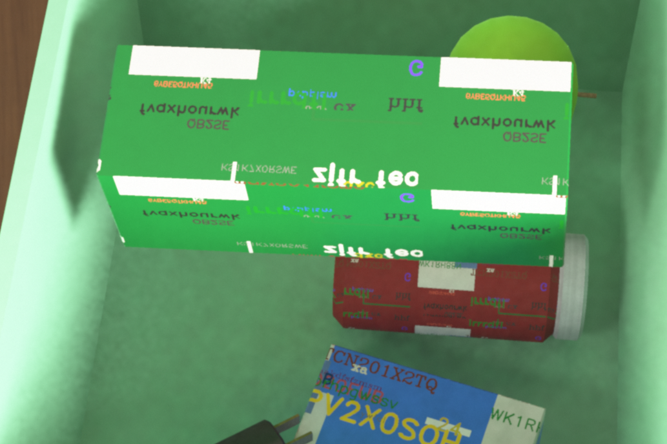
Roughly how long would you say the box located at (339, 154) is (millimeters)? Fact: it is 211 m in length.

It looks closer to 211 mm, so I'd double-check that 211 m.

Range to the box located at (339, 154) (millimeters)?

896 mm

